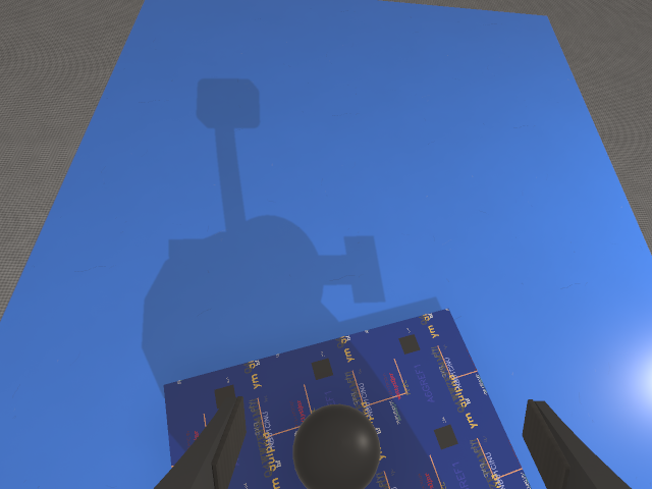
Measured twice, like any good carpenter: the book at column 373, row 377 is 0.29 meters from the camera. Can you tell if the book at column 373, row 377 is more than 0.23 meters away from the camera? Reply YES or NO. YES
